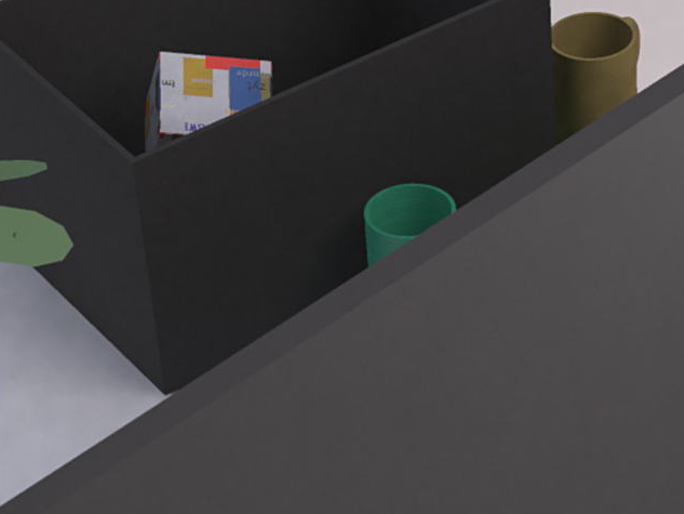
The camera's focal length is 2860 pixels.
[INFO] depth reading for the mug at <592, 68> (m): 2.35
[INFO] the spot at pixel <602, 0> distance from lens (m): 3.97
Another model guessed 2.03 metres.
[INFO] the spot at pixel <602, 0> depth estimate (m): 3.97
